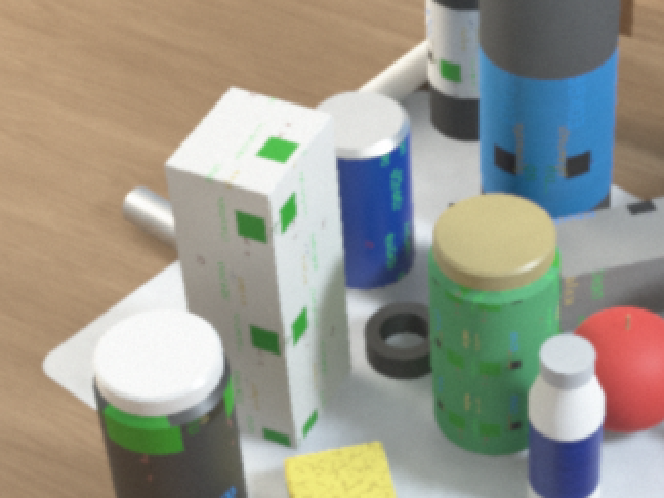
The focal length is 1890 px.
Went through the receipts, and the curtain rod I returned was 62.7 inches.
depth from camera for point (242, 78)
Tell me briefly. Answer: Around 56.5 inches.
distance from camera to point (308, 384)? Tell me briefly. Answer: That's 45 inches.
